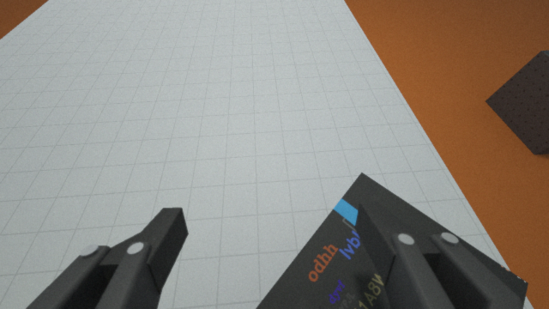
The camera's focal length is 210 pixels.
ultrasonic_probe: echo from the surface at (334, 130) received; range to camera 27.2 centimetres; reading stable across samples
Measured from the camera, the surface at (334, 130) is 27.2 centimetres away.
